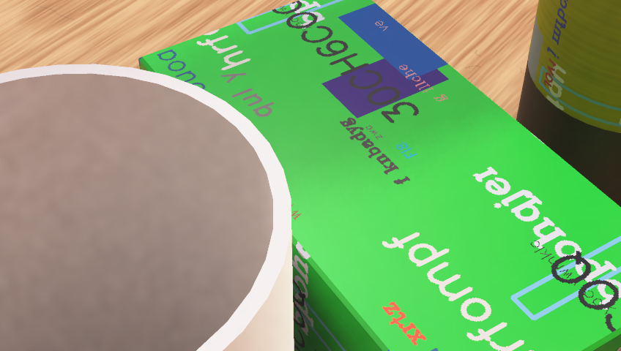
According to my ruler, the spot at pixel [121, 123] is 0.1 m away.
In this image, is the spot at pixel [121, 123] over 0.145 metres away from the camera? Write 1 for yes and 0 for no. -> 0
